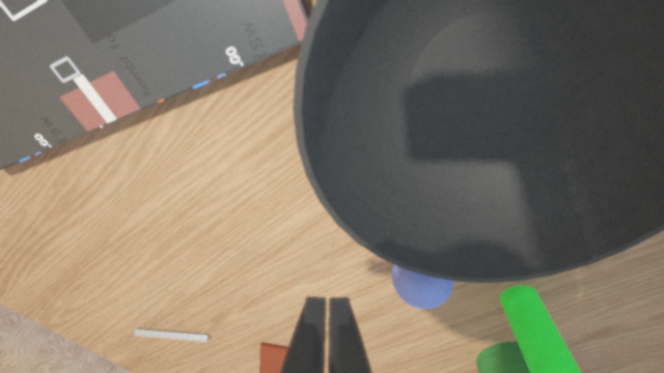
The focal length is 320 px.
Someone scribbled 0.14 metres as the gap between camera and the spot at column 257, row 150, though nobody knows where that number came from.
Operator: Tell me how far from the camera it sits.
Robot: Depth: 0.184 metres.
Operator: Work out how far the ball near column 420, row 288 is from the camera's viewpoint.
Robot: 0.183 metres from the camera.
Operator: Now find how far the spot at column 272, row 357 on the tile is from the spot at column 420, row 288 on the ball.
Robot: Just about 0.19 metres.
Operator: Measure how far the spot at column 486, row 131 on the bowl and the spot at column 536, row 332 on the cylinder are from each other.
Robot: About 0.132 metres apart.
